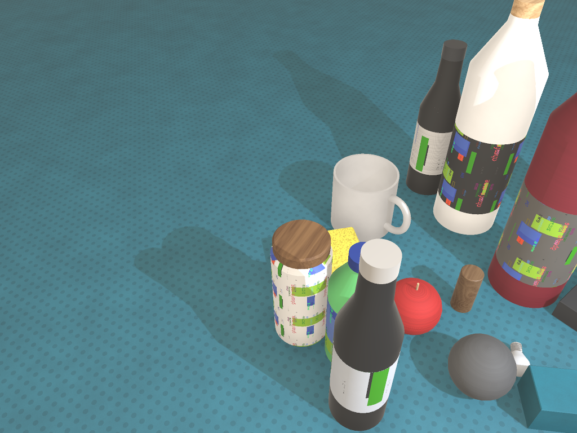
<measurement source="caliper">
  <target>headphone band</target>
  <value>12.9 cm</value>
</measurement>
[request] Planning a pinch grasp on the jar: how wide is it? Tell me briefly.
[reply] Somewhere near 5.8 cm.
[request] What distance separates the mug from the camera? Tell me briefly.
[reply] Somewhere near 63.2 cm.
